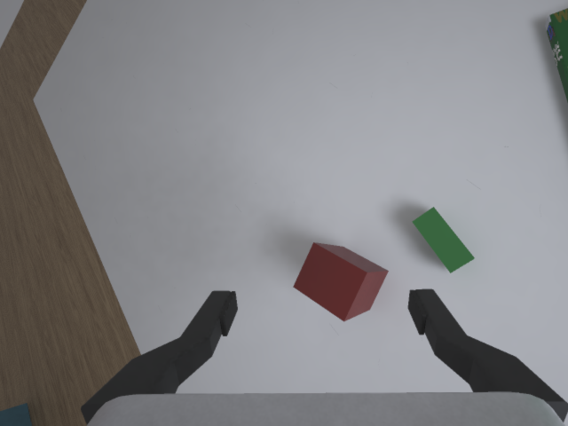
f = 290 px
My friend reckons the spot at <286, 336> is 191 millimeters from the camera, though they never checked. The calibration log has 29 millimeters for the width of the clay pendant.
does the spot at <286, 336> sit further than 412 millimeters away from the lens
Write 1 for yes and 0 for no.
0
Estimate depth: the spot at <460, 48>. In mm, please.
262 millimeters, roughly.
